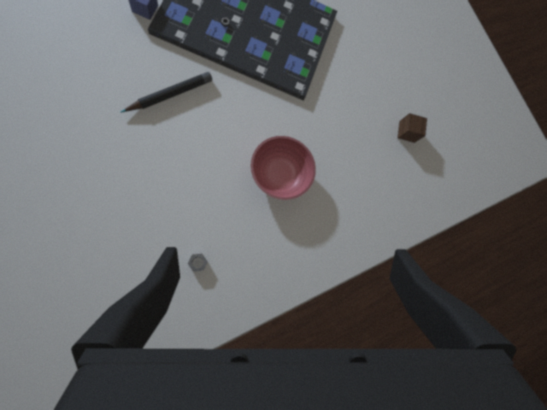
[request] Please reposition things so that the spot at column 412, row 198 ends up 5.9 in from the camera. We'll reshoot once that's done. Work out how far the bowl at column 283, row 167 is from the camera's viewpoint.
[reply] 16.6 in
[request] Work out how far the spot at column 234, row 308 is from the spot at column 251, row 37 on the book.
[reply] 13.6 in
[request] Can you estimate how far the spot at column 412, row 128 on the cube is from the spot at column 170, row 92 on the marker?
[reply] 12.2 in
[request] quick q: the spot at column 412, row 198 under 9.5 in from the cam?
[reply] Nope
